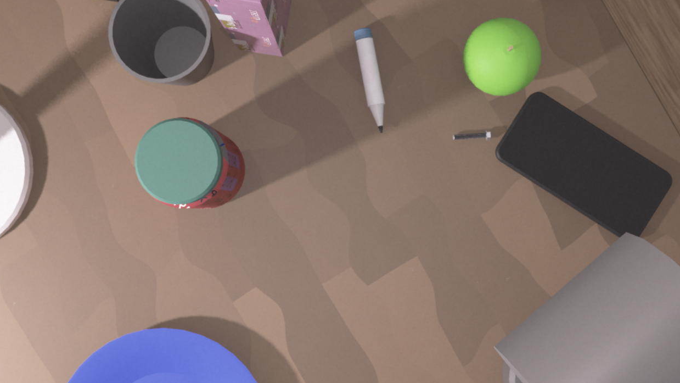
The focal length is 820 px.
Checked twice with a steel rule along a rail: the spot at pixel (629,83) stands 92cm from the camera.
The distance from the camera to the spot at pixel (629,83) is 92cm.
